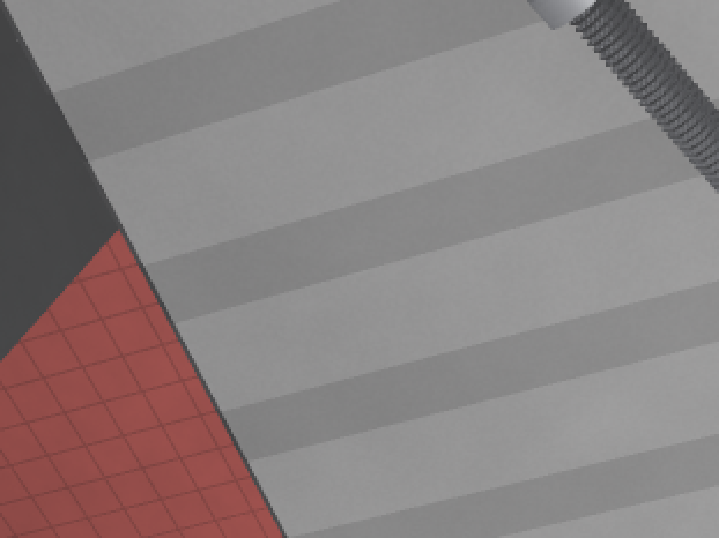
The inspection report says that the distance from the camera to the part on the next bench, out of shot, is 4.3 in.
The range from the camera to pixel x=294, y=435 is 6.7 in.
